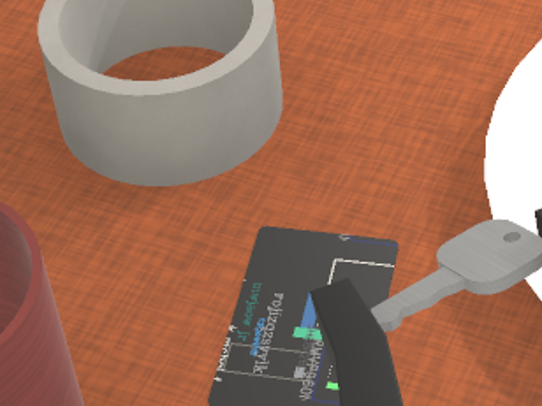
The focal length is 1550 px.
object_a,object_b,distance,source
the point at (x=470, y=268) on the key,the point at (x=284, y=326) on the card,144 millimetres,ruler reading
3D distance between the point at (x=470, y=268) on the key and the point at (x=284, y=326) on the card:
144 millimetres
